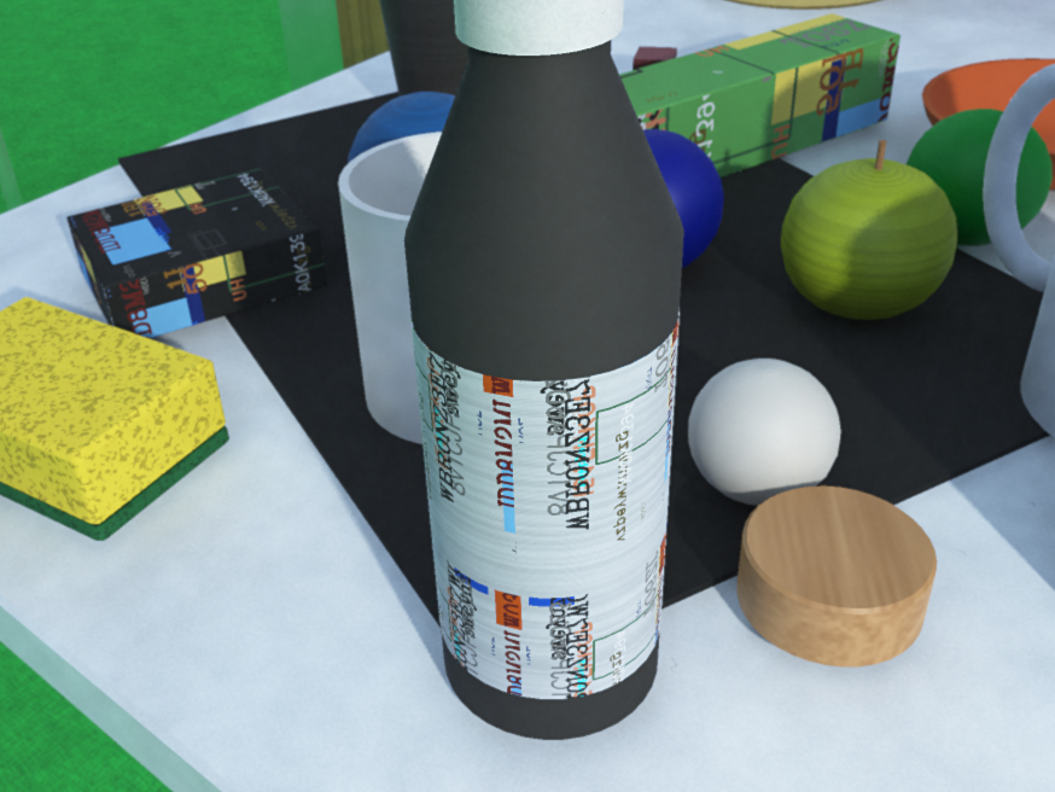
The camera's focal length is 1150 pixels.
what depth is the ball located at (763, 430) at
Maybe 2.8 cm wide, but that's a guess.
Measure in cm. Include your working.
True span ~ 4.1 cm
Opposite edges: (692, 452), (833, 405)
Span in the image = sqrt((833 - 692)**2 + (452 - 405)**2) = 149 px
Depth = focal length * true span / span in the image = 1150 * 4.1 / 149 = 31.6 cm
